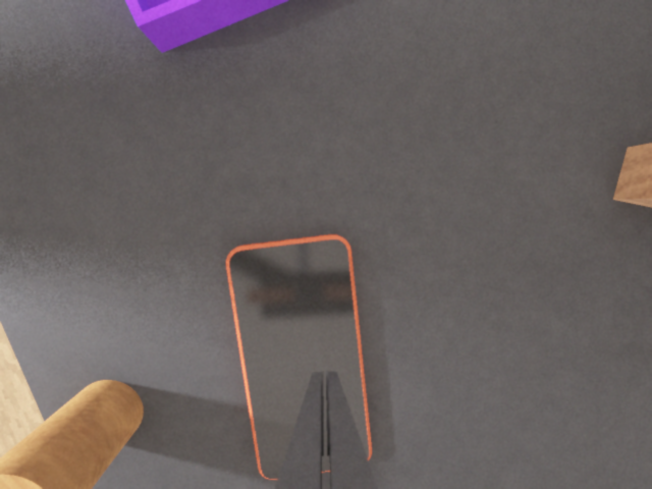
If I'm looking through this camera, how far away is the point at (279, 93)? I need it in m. 0.172
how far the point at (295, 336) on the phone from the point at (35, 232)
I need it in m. 0.156
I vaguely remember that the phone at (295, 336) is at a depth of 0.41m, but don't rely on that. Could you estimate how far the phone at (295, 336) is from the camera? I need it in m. 0.181
